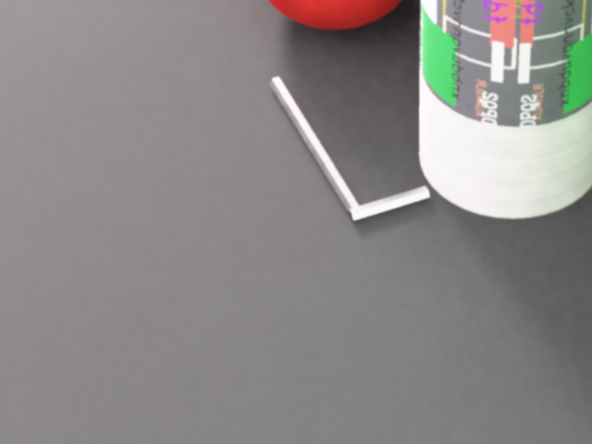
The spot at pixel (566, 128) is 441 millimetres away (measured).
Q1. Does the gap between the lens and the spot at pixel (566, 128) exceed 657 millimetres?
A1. No.

